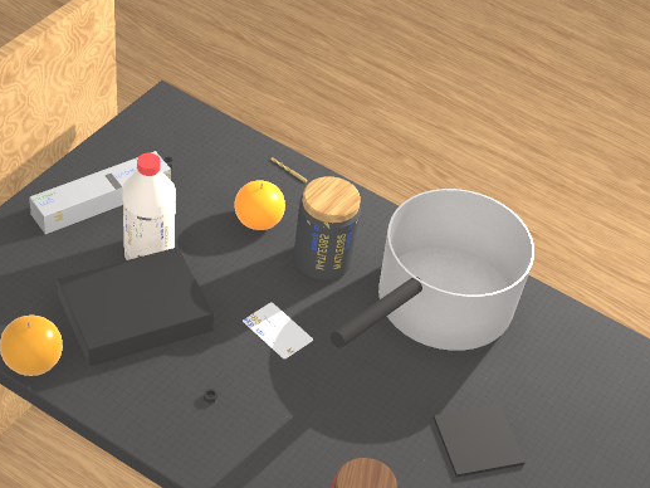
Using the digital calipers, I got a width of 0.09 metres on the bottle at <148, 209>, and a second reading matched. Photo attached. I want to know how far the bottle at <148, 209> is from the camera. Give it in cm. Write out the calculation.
Real span = 9.0 cm, as given
Endpoints: (123, 206), (174, 206)
Apparent span = 174 - 123 = 51 px
Focal length ≈ 1270 px
Depth = focal length × real span / apparent span = 1270 × 9.0 / 51 = 224.1 cm
